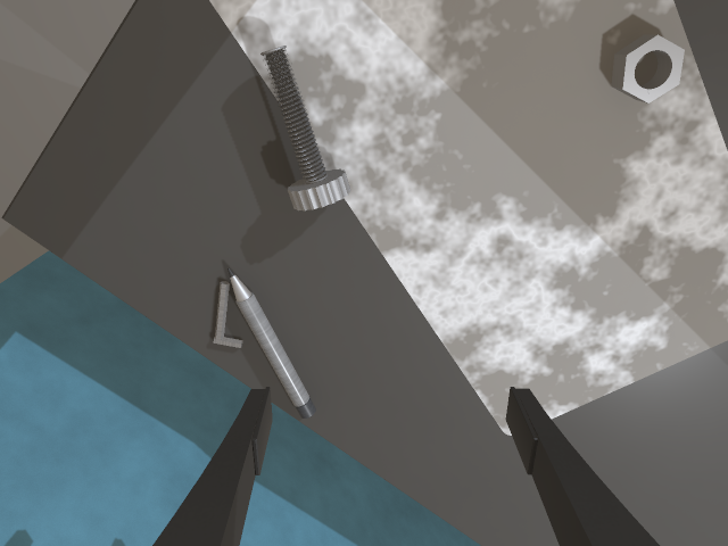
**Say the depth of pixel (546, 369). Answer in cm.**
40.9

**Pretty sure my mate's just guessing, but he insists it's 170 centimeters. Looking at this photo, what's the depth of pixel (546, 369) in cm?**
40.9

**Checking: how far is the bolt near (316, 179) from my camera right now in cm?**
32.4

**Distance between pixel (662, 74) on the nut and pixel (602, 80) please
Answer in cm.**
3.3

